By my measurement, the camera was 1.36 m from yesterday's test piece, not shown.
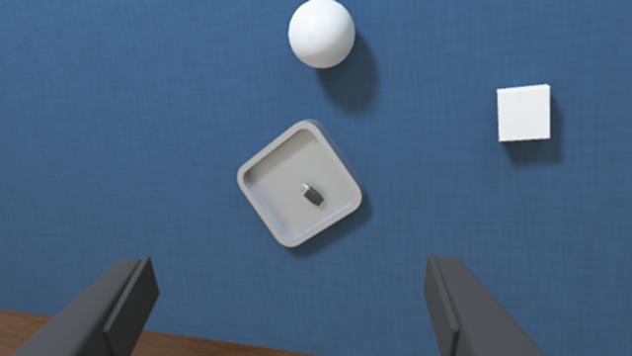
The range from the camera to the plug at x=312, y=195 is 0.44 m.
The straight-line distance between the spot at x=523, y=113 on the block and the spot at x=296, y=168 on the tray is 0.22 m.
